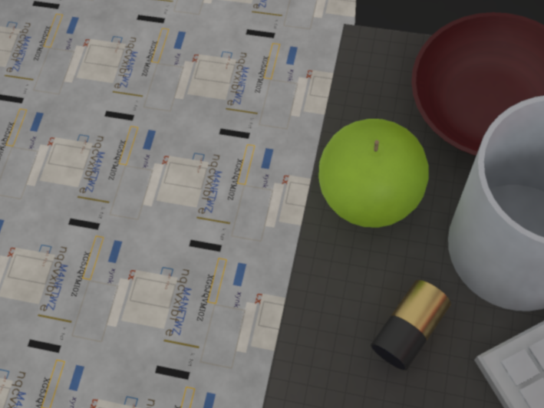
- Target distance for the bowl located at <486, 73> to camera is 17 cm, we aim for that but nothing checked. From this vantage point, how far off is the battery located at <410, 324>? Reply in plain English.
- Measured from the camera, the battery located at <410, 324> is 46.6 cm away.
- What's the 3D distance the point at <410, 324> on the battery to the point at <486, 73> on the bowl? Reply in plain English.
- Straight-line distance, the point at <410, 324> on the battery to the point at <486, 73> on the bowl: 20 cm.
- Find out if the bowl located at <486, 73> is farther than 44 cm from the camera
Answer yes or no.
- Yes
